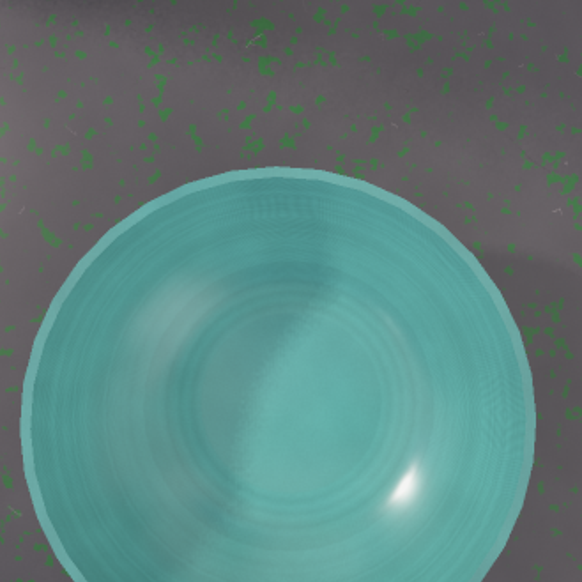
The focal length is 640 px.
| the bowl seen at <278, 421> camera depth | 8.9 in. |
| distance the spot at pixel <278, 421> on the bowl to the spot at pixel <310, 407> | 0.5 in. |
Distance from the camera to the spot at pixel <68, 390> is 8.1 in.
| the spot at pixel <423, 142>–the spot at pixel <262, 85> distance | 2.4 in. |
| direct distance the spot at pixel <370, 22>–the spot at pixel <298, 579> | 7.6 in. |
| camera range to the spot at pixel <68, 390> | 8.1 in. |
